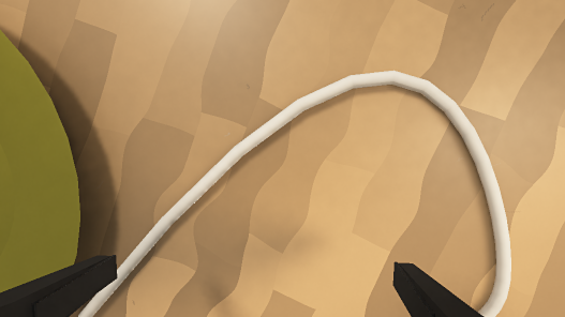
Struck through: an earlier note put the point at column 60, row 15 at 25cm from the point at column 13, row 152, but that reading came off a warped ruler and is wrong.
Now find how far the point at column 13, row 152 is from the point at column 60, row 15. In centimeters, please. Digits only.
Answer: 7.8
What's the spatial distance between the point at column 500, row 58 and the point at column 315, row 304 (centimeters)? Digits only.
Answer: 16.7
